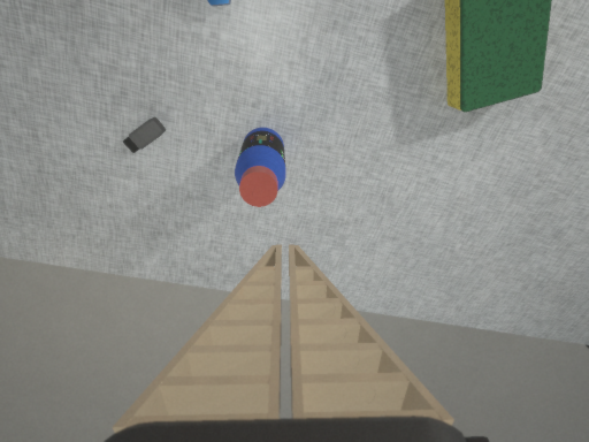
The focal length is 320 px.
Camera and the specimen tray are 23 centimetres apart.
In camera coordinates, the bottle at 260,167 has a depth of 25 centimetres.
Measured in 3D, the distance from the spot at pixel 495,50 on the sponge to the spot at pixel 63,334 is 184 centimetres.
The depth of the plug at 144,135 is 32 centimetres.
